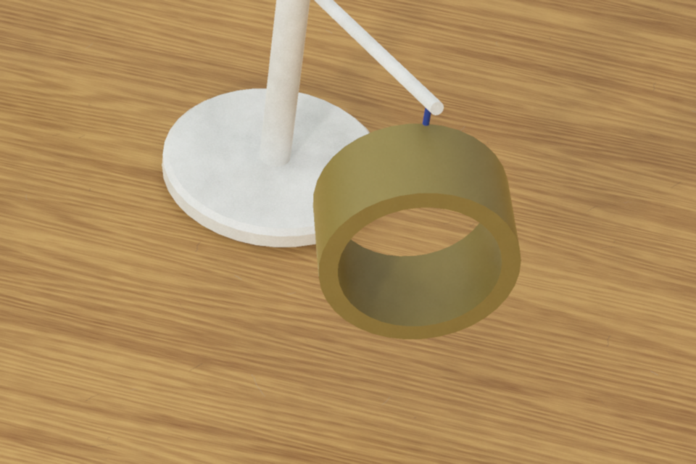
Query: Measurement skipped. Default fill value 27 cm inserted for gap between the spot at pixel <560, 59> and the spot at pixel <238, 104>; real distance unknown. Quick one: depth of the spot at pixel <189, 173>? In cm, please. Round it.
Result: approximately 124 cm
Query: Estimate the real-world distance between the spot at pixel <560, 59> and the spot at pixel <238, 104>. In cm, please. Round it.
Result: approximately 21 cm
